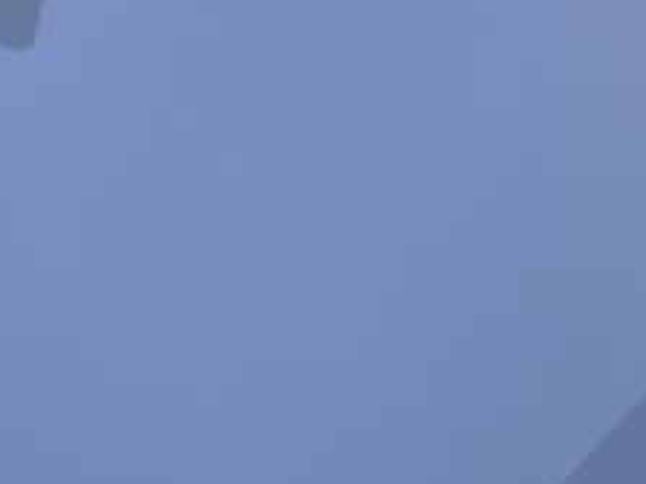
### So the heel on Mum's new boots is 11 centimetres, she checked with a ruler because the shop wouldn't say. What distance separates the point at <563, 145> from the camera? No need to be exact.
15 centimetres.

